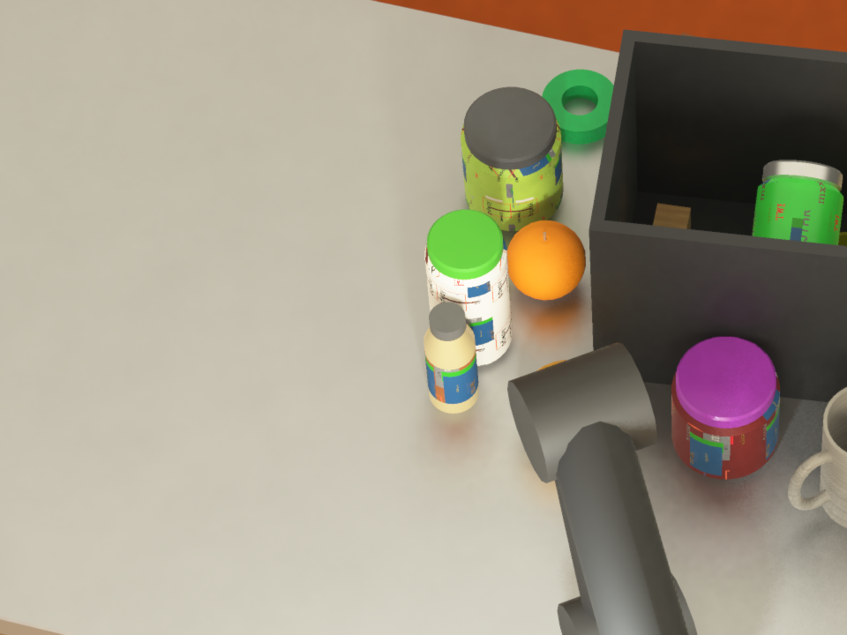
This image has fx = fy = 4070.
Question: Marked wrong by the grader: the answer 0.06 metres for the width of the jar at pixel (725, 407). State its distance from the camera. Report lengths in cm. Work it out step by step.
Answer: Actual size: about 8.7 cm
Endpoints: (671, 407), (779, 407)
Size in the image = 779 - 671 = 108 px
Depth = focal length * actual size / size in the image = 4070 * 8.7 / 108 = 327.9 cm
